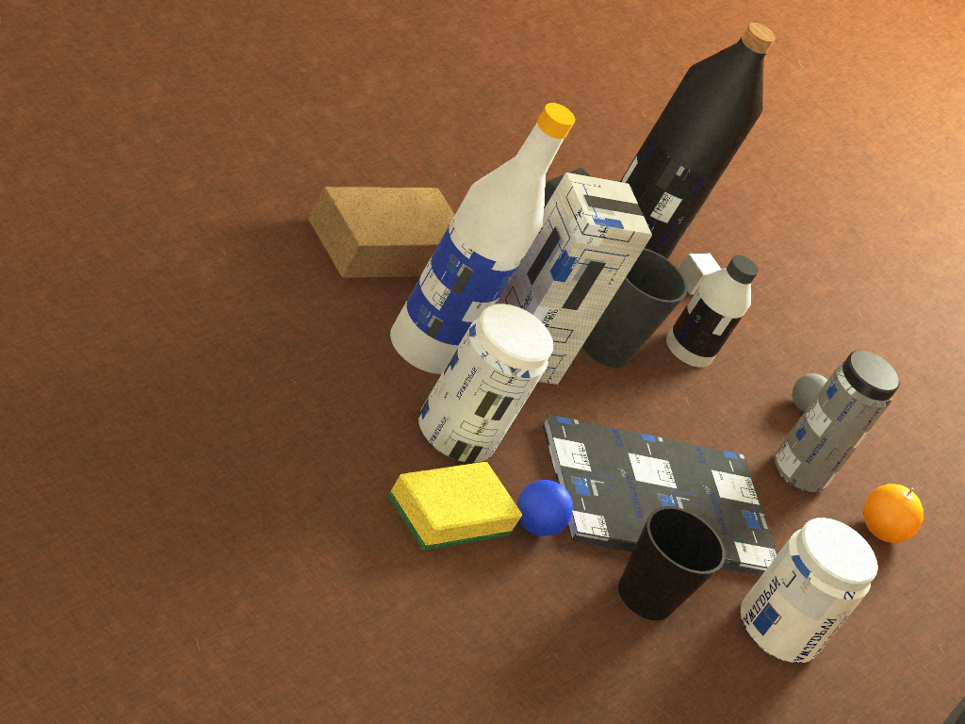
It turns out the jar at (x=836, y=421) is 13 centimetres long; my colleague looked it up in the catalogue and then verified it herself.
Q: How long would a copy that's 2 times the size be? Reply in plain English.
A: It works out to 26 centimetres.
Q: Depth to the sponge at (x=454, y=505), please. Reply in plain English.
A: Along the camera's viewing axis, the sponge at (x=454, y=505) is 176 centimetres out.
